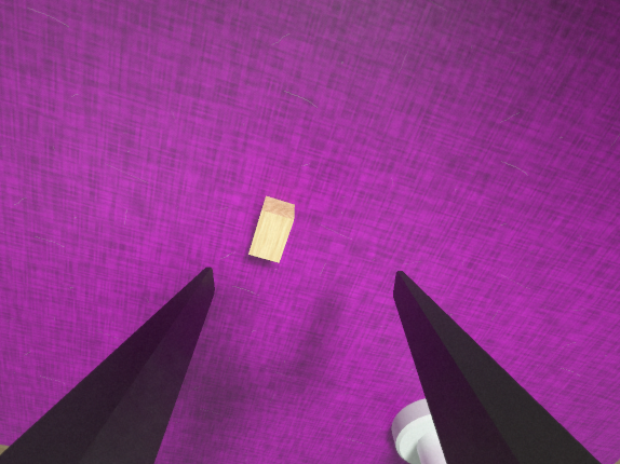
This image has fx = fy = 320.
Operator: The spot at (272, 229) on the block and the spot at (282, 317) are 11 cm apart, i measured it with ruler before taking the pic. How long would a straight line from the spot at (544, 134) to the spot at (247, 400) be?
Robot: 36.4 cm
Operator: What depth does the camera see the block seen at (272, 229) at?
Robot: 23 cm
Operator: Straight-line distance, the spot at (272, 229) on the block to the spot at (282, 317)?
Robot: 11 cm
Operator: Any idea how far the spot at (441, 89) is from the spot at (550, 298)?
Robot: 21.7 cm
